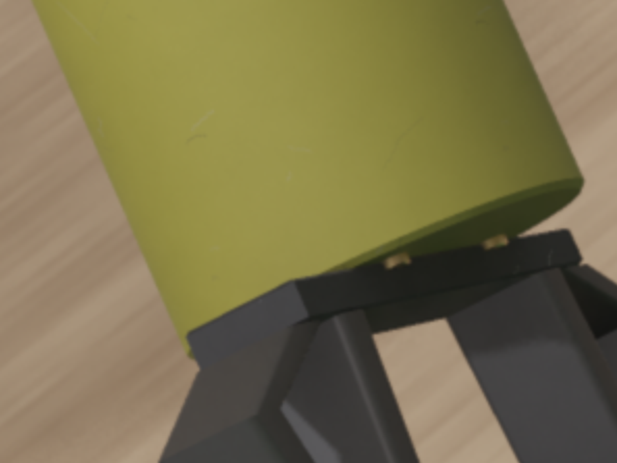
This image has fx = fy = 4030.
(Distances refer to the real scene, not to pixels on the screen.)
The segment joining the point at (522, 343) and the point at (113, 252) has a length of 15.8 cm.
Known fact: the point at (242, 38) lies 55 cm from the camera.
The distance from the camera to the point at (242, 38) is 55 cm.
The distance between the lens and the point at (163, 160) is 55.8 cm.
